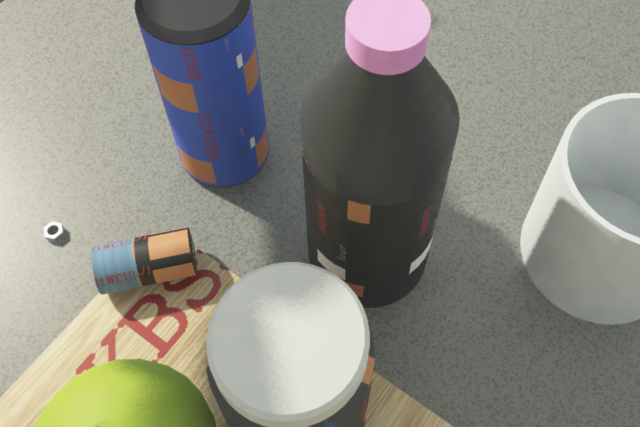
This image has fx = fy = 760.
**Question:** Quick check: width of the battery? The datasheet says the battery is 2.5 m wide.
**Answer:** It looks closer to 2.5 cm, so I'd double-check that 2.5 m.

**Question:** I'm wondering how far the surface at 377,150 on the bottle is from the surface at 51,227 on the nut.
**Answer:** approximately 22.8 cm

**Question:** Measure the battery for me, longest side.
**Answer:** approximately 5.2 cm

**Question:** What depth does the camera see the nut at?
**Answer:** approximately 42.5 cm

